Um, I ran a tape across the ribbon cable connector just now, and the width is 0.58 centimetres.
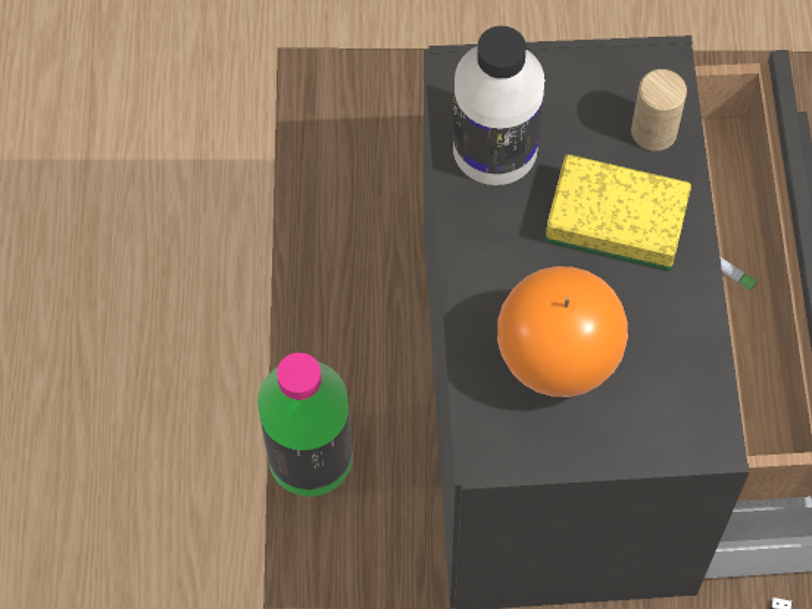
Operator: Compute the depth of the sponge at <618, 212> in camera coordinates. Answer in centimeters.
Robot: 130
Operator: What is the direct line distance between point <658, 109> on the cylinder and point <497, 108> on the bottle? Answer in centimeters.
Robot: 11
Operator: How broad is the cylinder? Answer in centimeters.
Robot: 3
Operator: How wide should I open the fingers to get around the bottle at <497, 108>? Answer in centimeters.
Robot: 5
